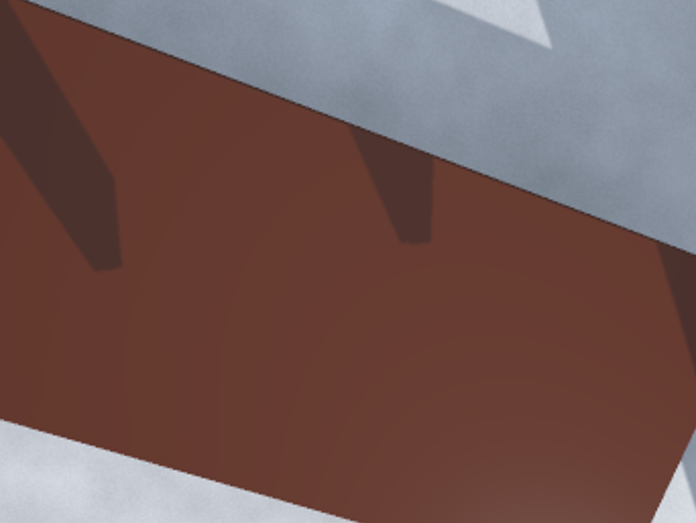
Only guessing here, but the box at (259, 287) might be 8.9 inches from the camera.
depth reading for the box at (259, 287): 6.1 inches
